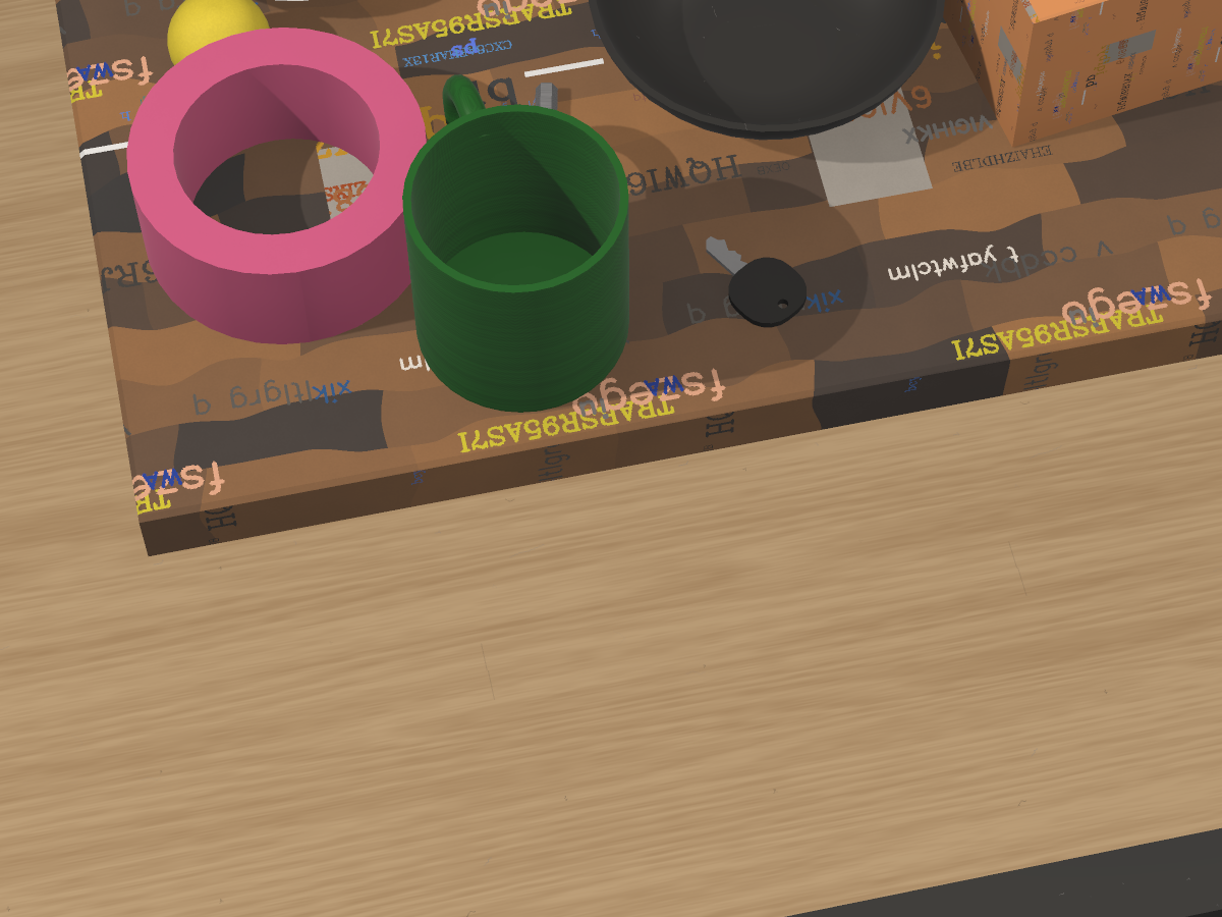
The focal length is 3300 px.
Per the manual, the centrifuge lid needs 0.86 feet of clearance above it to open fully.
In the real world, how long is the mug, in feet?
0.4 feet
